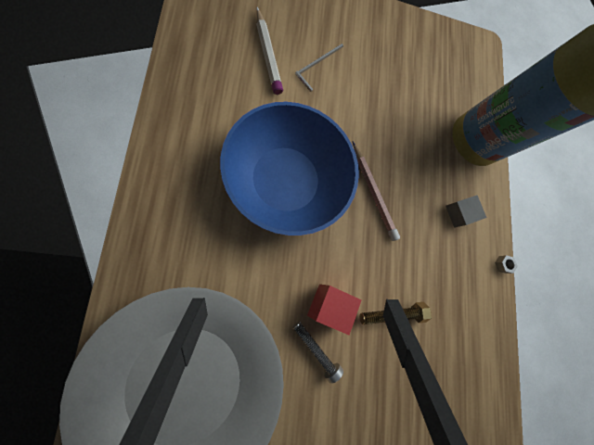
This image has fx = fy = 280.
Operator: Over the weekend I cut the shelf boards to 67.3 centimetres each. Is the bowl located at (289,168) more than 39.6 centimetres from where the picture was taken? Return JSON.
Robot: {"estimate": false}
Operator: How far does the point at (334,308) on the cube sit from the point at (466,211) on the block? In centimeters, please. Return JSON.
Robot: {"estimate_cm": 16.5}
